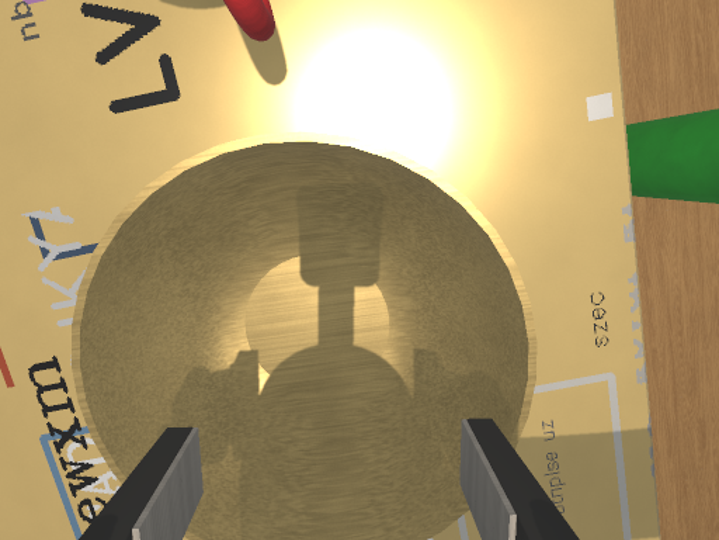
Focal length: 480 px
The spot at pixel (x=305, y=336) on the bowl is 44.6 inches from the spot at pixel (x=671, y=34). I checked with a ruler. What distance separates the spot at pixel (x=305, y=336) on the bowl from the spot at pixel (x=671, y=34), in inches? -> 44.6 inches.
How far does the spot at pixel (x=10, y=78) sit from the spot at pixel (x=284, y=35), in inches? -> 4.2 inches.
